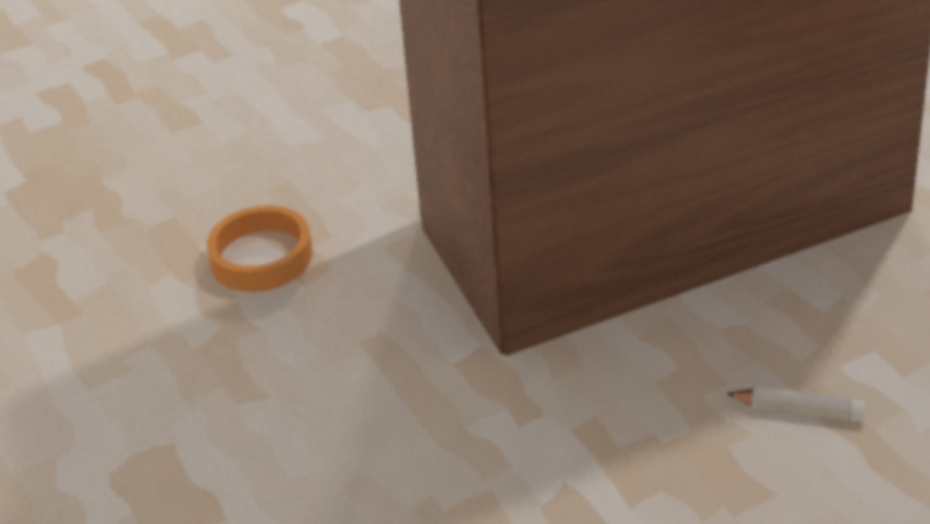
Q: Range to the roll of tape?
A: Around 141 cm.
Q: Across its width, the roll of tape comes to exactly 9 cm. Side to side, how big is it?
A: 9 cm, going by the figure you gave.
